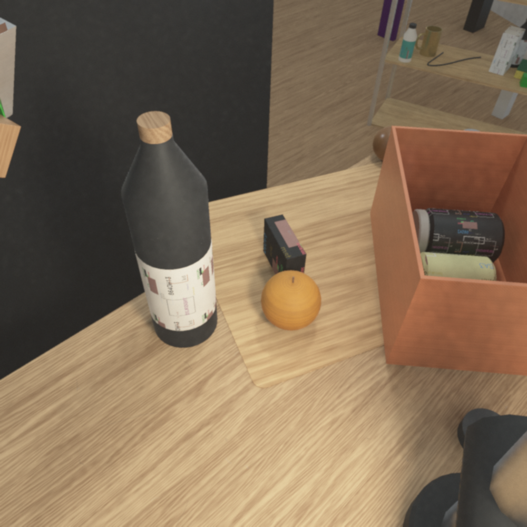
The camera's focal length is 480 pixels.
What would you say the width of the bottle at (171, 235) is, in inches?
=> Looks like 3.3 inches.
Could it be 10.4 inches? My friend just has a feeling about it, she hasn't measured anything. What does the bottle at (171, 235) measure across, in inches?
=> That'd be about 3.3 inches.
